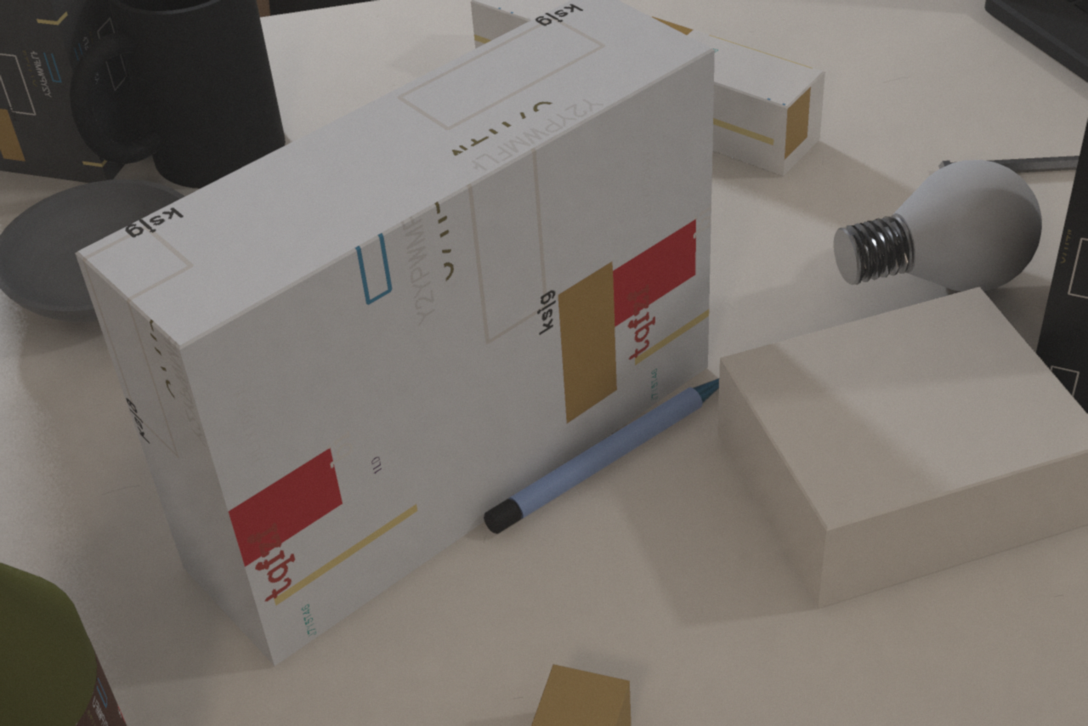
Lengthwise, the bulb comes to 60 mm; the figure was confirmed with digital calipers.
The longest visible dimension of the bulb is 60 mm.
